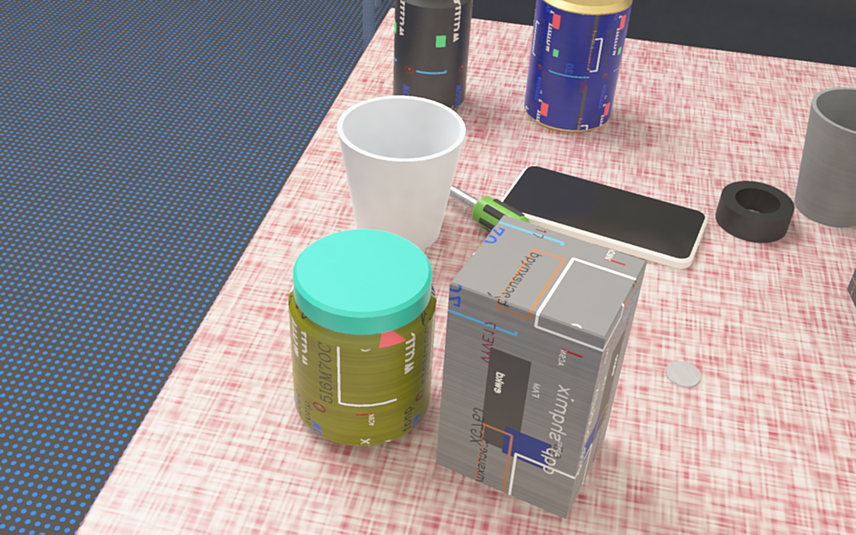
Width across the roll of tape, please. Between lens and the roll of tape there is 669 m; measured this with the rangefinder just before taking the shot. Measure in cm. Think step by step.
669 m can't be right, so I'll go by the picture.
Depth ≈ 66.9 cm
Opposite edges: (719, 201), (790, 222)
Apparent size = √((790 − 719)² + (222 − 201)²) = 74 px
Focal length ≈ 940 px
Actual size = depth × apparent size / focal length = 66.9 × 74 / 940 = 5.3 cm
